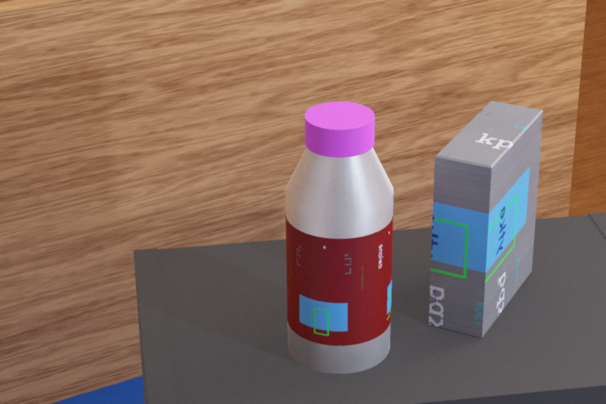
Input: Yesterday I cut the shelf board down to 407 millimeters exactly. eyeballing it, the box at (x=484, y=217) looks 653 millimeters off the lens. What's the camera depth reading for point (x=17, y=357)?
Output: Estimated at 1088 millimeters.
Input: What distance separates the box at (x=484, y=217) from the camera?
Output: Depth: 647 millimeters.
